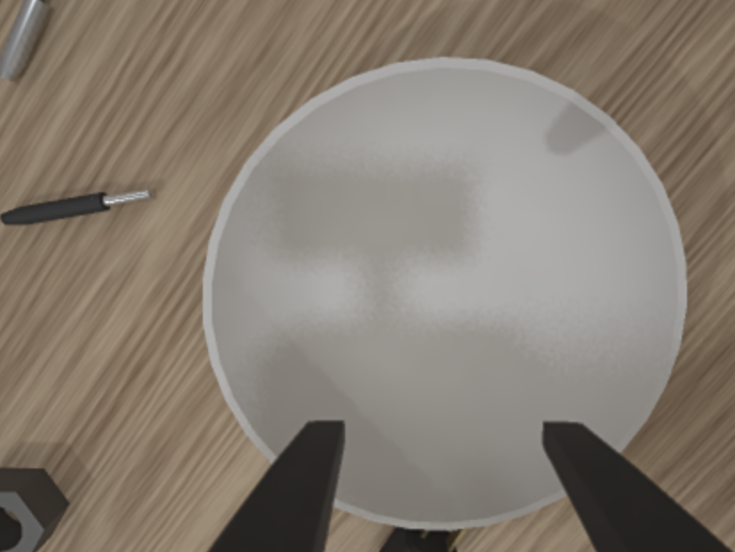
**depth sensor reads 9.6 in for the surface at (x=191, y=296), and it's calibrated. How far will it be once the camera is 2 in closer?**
7.6 in.

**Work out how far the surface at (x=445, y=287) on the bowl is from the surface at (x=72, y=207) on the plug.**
About 6.6 in.

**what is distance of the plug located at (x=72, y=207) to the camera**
About 9 in.

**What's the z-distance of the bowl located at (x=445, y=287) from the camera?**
About 9.2 in.

